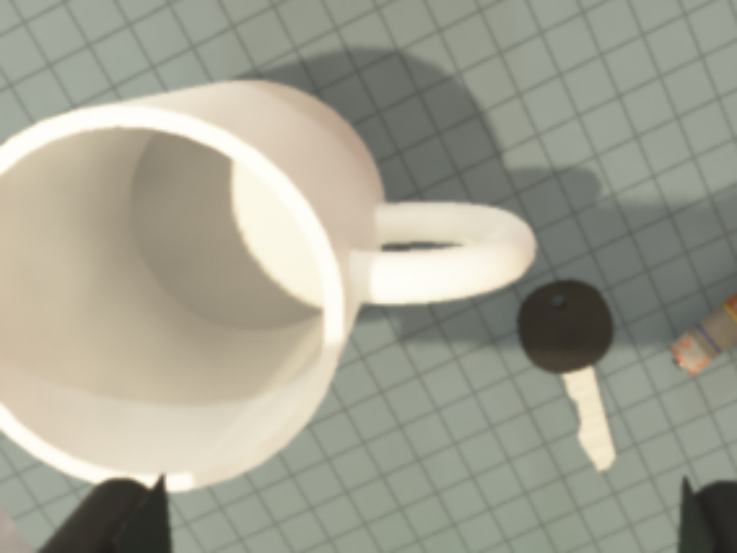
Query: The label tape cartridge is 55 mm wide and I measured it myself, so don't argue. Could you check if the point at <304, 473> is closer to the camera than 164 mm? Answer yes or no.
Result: no
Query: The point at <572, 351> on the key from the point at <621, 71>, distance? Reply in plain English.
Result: A straight line from the point at <572, 351> on the key to the point at <621, 71> would be 77 mm long.
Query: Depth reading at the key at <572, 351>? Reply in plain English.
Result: The key at <572, 351> sits 239 mm from the camera.
